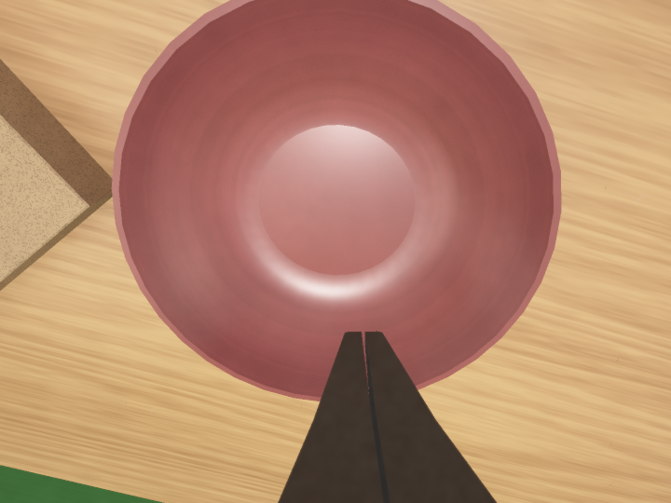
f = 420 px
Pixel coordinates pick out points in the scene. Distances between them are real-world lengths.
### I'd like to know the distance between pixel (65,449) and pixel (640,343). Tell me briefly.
Roughly 39.4 cm in a straight line.

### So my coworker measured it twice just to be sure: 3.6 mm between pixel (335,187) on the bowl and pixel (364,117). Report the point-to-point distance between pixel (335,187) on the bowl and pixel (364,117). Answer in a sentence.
Roughly 3.6 cm. The 3.6 mm figure must have the wrong number or unit.

